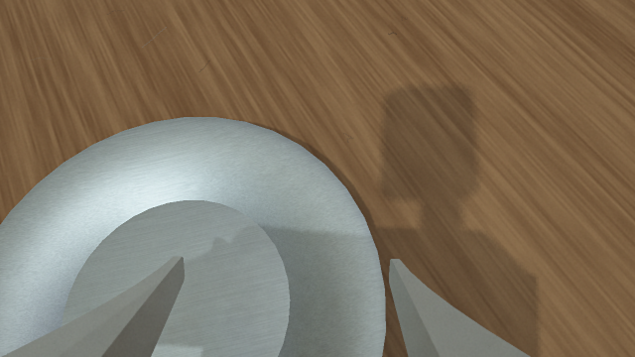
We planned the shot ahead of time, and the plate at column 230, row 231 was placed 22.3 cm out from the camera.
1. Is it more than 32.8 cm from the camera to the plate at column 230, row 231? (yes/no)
No
